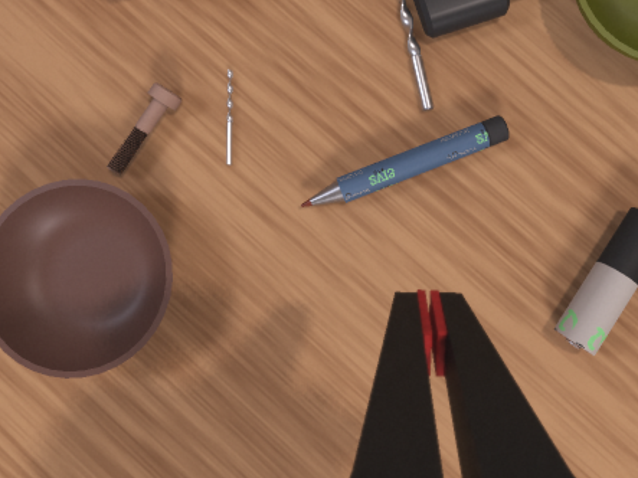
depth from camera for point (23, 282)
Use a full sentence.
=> The distance between the lens and point (23, 282) is 28.2 cm.
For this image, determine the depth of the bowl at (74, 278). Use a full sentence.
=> The z-distance from the camera to the bowl at (74, 278) is 28.4 cm.
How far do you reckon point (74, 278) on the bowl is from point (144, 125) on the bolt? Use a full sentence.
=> Measured in 3D, the distance from point (74, 278) on the bowl to point (144, 125) on the bolt is 8.2 cm.
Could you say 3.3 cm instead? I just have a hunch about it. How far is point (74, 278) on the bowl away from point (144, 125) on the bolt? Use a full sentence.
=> Point (74, 278) on the bowl and point (144, 125) on the bolt are 8.2 cm apart.
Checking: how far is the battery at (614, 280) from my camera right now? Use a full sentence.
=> The distance from the camera to the battery at (614, 280) is 23.6 cm.
